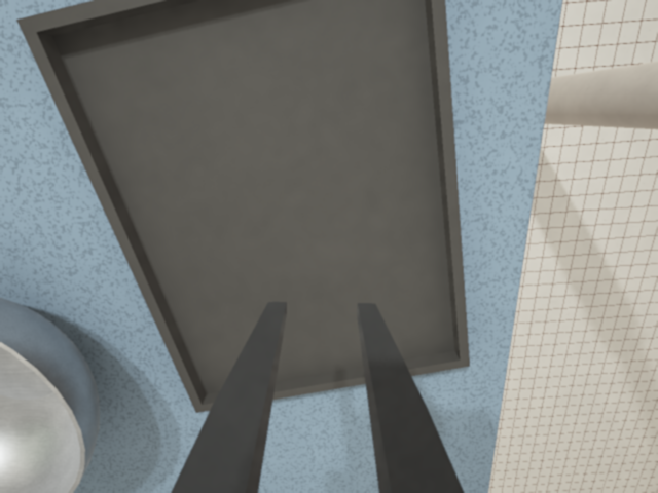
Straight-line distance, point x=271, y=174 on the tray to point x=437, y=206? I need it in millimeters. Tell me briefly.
Somewhere around 115 mm.
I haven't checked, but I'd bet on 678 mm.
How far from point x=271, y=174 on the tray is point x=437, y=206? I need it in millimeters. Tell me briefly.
Looks like 115 mm.
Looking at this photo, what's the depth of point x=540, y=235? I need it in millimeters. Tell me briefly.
Roughly 1082 mm from the viewpoint.
